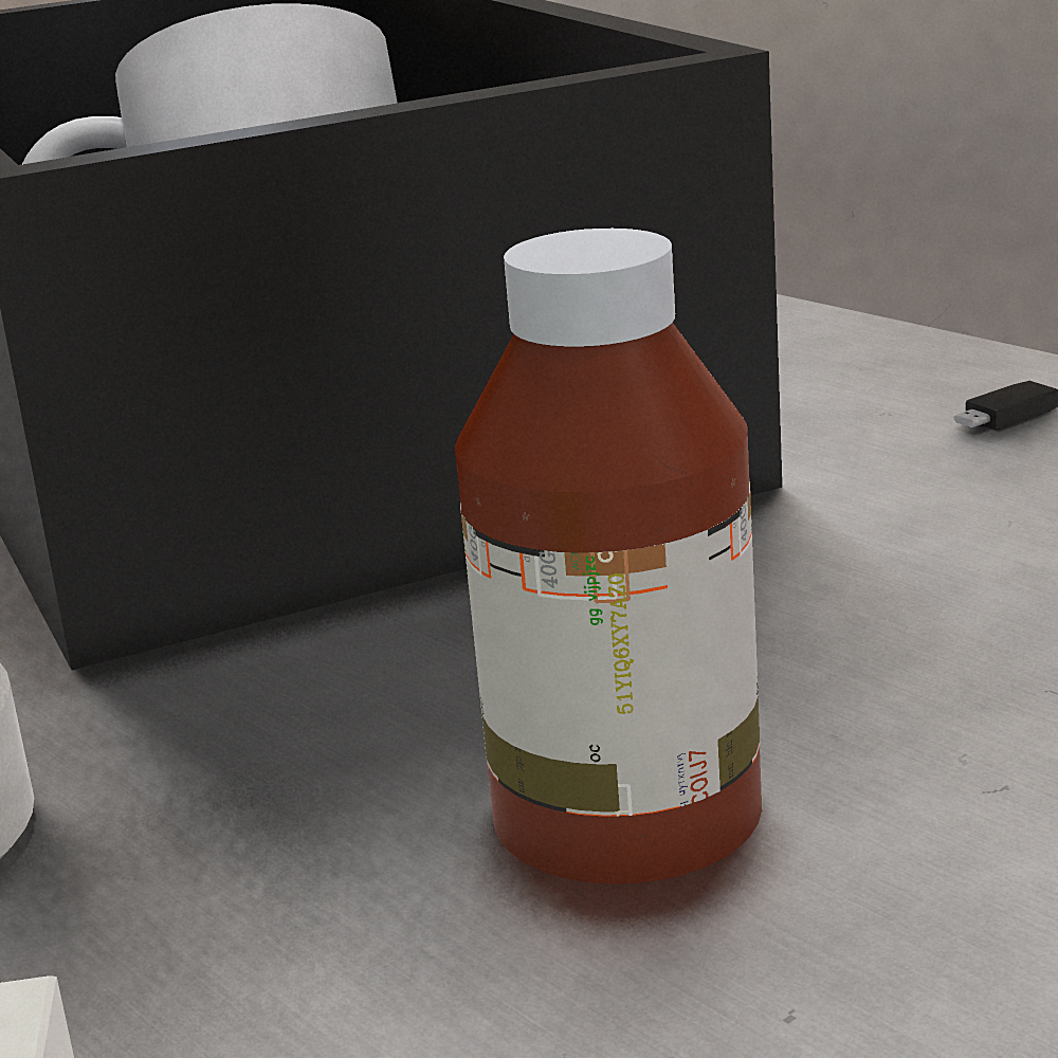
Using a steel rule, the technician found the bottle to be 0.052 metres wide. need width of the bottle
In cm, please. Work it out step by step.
Actual span = 5.2 cm (from the question)
So the width is 5.2 cm.
